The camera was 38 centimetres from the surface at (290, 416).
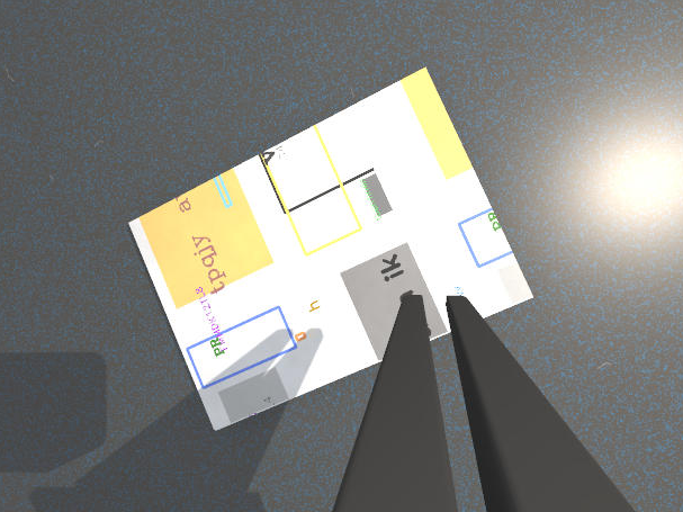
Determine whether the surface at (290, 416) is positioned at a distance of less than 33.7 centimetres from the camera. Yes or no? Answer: no
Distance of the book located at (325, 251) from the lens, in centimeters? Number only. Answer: 35.5
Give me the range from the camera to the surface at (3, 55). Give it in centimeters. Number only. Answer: 45.7
